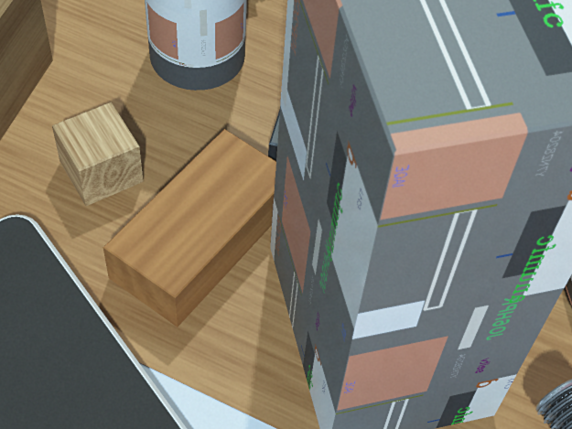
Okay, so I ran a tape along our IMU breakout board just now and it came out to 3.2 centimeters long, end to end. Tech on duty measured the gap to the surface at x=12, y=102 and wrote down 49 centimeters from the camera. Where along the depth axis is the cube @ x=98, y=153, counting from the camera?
roughly 45.4 centimeters
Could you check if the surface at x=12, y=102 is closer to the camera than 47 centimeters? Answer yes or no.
no
